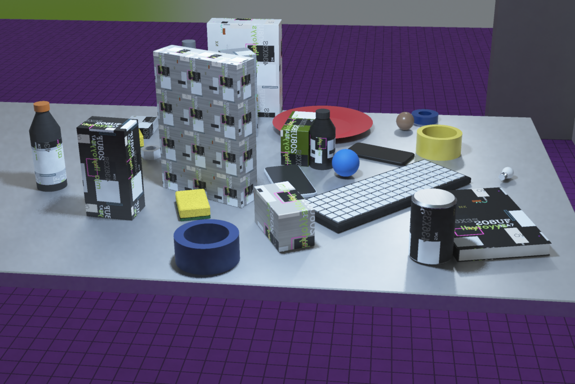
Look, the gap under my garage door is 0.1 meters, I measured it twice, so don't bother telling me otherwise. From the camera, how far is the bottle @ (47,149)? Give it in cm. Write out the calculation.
Physical size ≈ 5.8 cm
Endpoints: (31, 148), (62, 144)
Apparent size = √((62 - 31)² + (148 - 144)²) = 31 px
Focal length ≈ 830 px
Depth = focal length × physical size / apparent size = 830 × 5.8 / 31 = 155.3 cm
